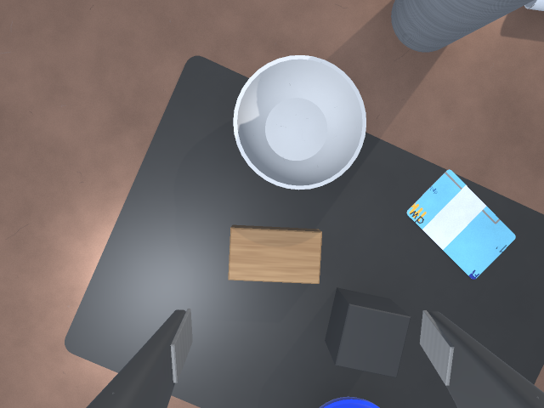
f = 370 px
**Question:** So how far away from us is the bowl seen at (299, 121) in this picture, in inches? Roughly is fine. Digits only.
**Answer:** 12

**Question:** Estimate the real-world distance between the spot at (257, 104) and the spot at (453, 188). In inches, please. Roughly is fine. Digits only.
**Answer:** 7

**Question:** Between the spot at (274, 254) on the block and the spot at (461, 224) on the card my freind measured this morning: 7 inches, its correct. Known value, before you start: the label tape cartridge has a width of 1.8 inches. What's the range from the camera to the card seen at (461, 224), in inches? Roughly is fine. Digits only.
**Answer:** 14

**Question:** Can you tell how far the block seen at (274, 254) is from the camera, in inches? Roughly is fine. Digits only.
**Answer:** 13

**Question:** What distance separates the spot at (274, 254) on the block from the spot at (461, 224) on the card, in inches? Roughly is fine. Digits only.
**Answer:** 7

